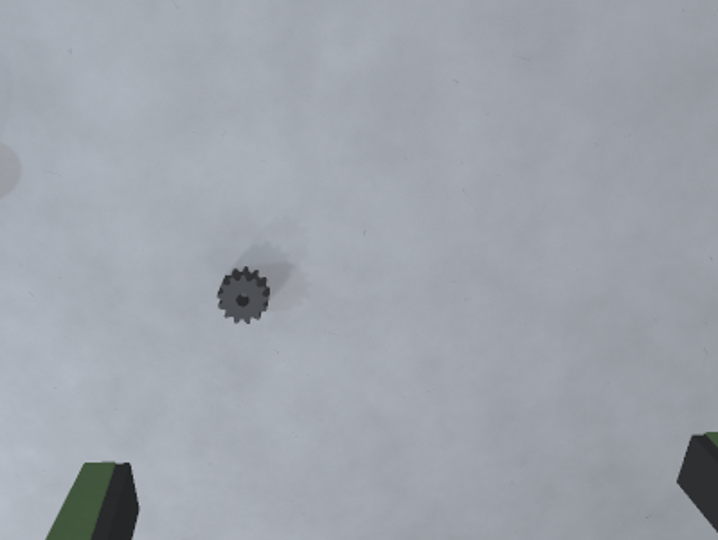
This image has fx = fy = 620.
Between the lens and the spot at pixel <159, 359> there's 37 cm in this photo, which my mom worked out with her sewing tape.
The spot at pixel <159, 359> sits 37 cm from the camera.
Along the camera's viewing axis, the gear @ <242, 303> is 35 cm out.
